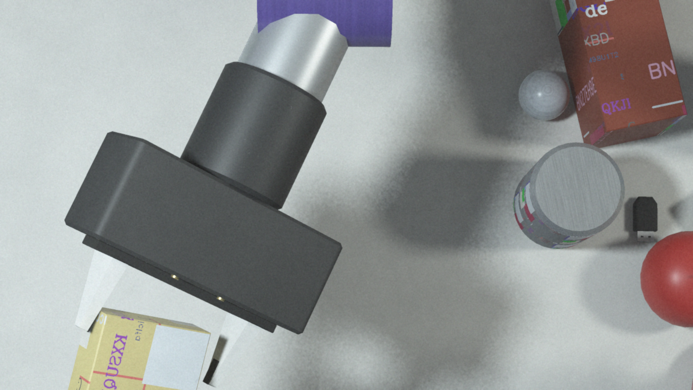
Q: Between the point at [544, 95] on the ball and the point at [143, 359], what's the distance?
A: 46.8 centimeters
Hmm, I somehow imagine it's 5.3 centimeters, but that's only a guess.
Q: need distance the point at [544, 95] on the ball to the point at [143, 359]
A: 46.8 centimeters
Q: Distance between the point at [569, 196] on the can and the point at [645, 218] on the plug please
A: 12.8 centimeters
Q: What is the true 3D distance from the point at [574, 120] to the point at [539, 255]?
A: 12 centimeters
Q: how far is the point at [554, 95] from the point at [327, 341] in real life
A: 27.8 centimeters
